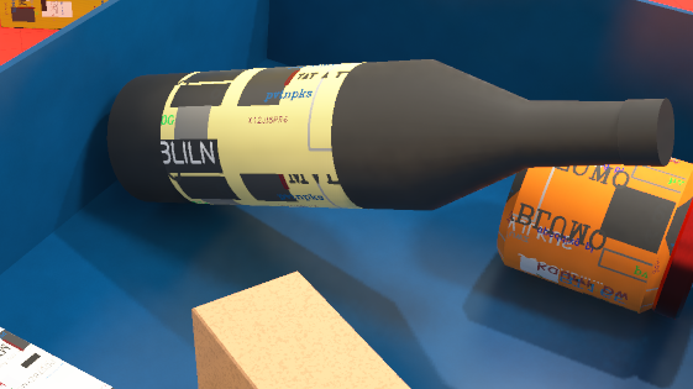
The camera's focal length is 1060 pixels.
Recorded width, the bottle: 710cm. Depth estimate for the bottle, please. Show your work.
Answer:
710cm can't be right, so I'll go by the picture.
Actual size ≈ 7.3 cm
Edge pixels: (390, 62), (390, 209)
Size in the image = 209 - 62 = 147 px
Depth = focal length * actual size / size in the image = 1060 * 7.3 / 147 = 52.6 cm
